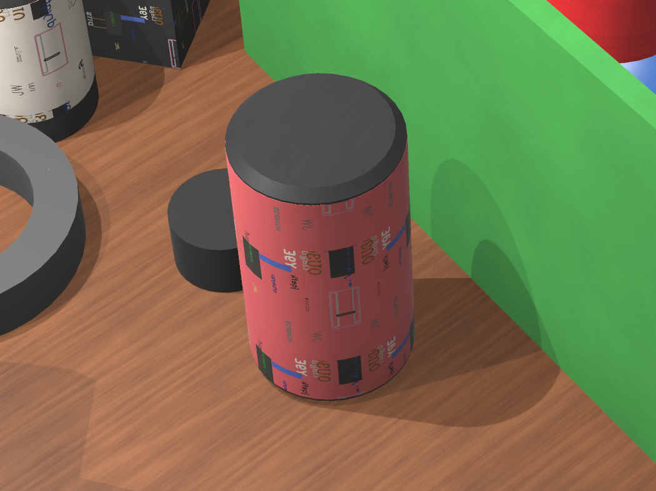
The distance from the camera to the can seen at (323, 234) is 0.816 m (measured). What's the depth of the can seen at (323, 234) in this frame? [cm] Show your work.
Distance from the camera ~ 81.6 cm (your figure)
Answer: 81.6 cm
